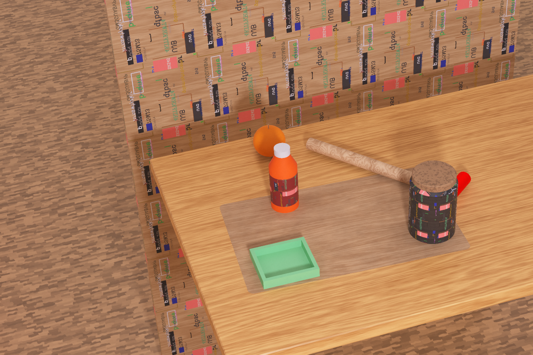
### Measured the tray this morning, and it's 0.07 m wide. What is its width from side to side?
0.07 m

